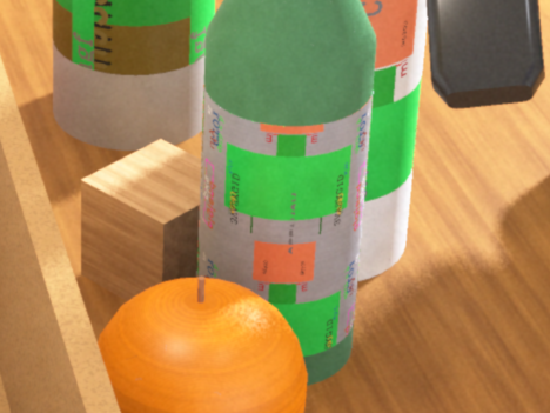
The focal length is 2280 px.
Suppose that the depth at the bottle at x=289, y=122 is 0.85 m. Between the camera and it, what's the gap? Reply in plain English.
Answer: The camera is 0.85 m from the bottle at x=289, y=122.
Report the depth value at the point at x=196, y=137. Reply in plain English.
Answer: It's 1.08 m away.
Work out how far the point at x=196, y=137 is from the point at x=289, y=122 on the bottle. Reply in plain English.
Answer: It comes to 0.234 m.
